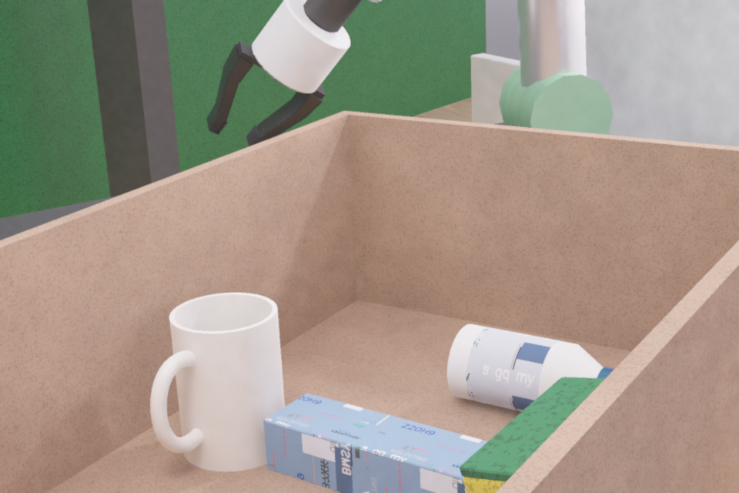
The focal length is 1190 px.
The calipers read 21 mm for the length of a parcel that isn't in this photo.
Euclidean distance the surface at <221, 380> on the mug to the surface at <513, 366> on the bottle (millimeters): 199
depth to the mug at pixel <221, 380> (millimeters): 751
